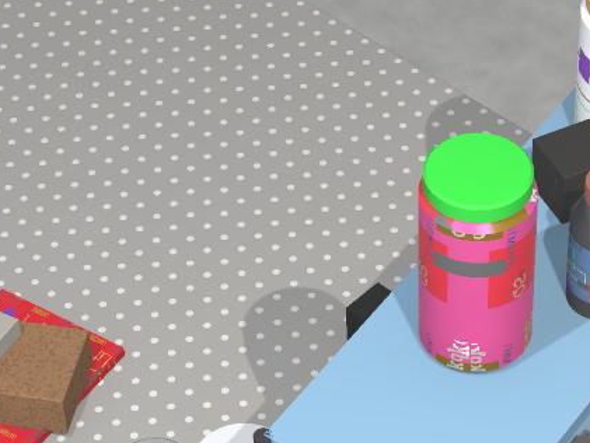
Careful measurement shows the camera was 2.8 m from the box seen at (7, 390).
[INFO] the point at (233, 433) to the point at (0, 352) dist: 0.3 m
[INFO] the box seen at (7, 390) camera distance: 2.8 m
